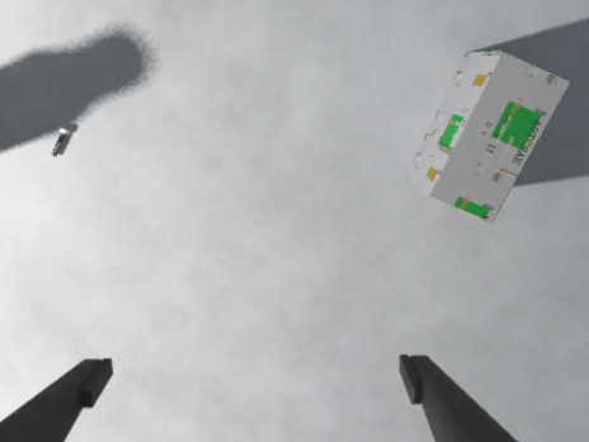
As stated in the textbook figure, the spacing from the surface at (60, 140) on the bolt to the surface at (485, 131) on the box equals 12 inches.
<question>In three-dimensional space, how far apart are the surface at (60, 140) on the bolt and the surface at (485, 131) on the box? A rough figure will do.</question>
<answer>12 inches.</answer>
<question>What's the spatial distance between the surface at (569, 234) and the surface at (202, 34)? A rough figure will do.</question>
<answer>13 inches.</answer>
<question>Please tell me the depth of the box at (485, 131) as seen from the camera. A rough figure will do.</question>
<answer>11 inches.</answer>
